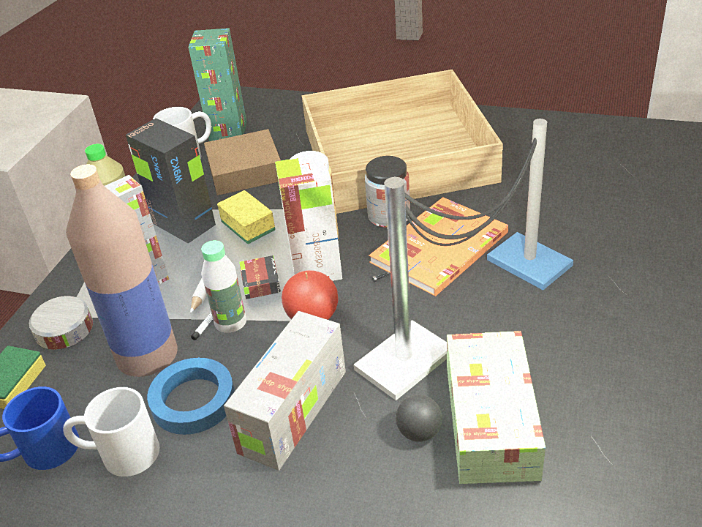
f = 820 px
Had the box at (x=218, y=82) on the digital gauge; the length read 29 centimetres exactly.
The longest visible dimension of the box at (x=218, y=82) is 29 centimetres.
